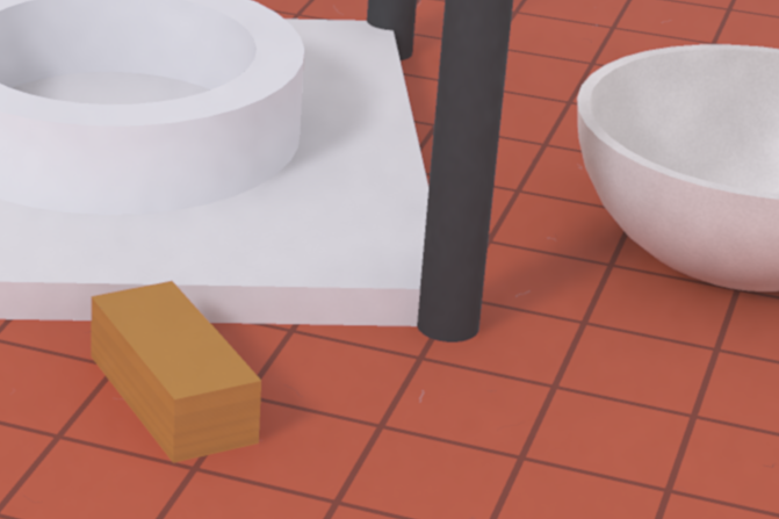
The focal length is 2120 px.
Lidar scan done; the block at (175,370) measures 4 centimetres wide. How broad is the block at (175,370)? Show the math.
Real span = 4.0 cm (given)
So the width is 4.0 cm.
